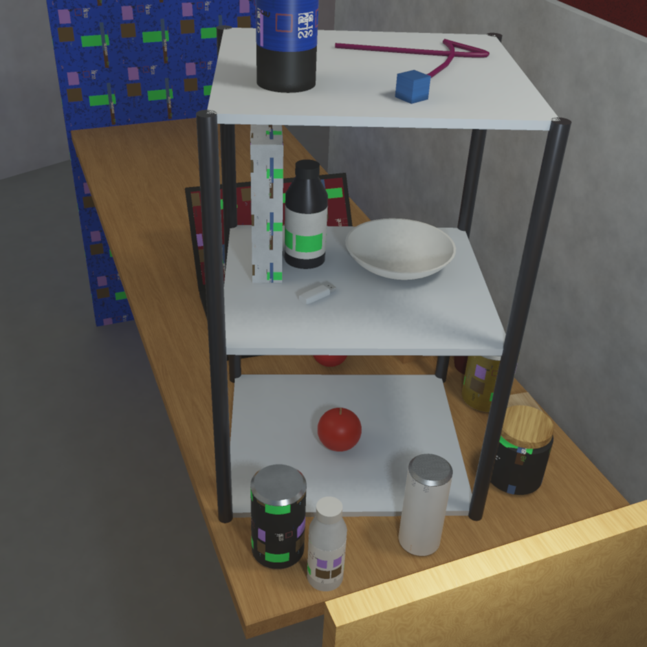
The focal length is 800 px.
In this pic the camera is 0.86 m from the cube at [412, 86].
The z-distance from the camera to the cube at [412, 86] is 0.86 m.
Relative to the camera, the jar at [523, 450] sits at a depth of 1.18 m.
